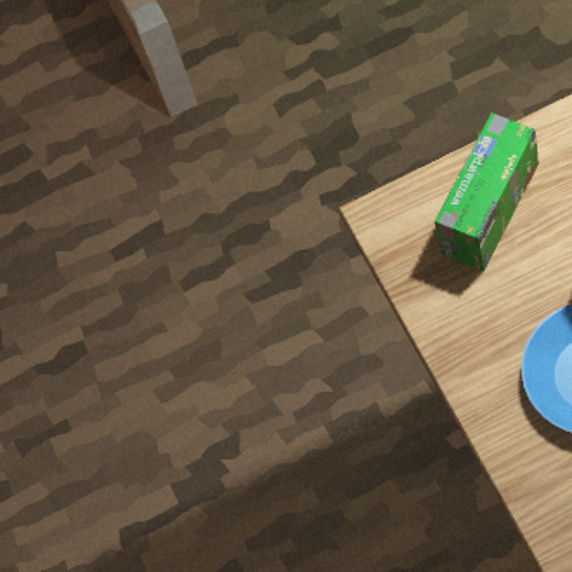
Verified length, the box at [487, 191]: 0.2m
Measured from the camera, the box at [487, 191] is 3.1m away.
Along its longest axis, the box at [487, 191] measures 0.2m.
